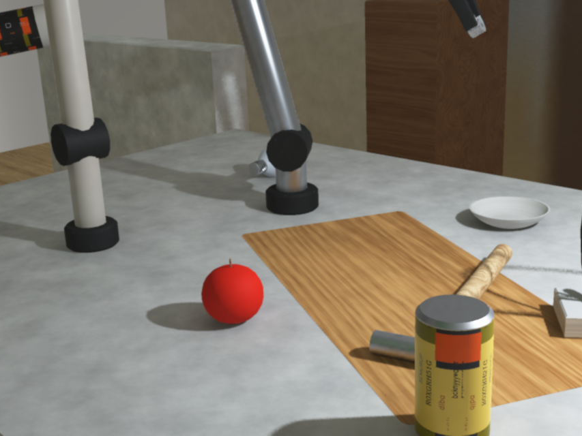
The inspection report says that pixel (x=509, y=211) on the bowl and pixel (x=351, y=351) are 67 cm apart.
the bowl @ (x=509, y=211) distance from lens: 168.9 cm
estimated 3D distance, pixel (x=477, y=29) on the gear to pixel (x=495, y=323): 65.2 cm
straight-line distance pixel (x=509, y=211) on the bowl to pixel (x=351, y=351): 67 cm
